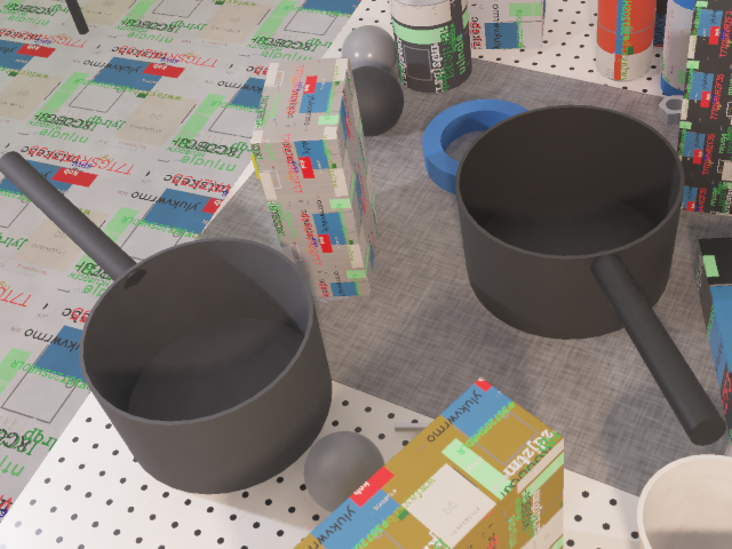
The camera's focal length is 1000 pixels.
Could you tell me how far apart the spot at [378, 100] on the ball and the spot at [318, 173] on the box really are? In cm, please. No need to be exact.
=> Looks like 21 cm.
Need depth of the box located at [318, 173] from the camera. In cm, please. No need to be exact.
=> The box located at [318, 173] sits about 73 cm away.
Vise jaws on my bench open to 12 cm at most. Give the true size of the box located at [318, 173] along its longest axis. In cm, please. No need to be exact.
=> Somewhere around 19 cm.
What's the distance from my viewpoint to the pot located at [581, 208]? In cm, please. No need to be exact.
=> Depth: 86 cm.
